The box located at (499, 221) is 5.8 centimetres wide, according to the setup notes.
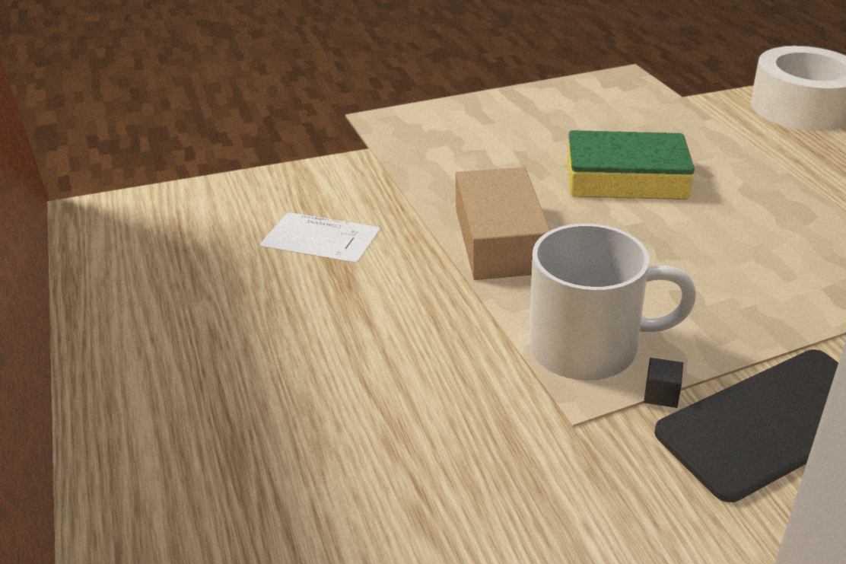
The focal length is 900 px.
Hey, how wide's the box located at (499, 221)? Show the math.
True size ≈ 5.8 cm, as given
No estimate is needed, so the answer is 5.8 cm.
